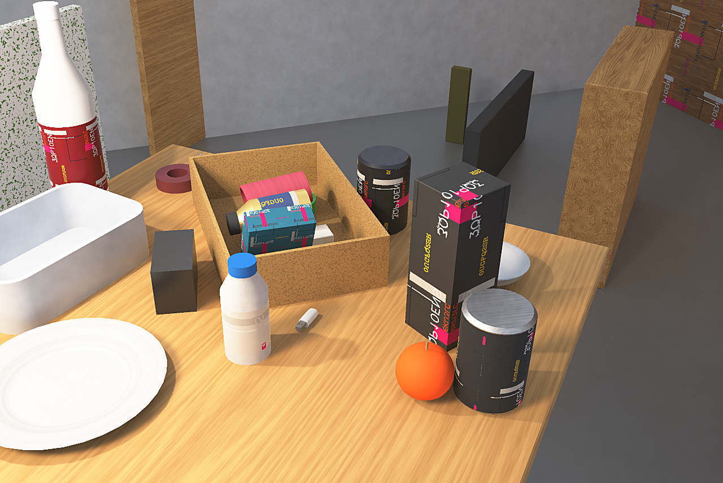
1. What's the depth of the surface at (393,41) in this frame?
Somewhere near 3834 millimetres.
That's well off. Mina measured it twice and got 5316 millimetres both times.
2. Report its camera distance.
From what you told me, 5316 millimetres.
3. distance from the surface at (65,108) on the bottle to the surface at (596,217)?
It comes to 2688 millimetres.
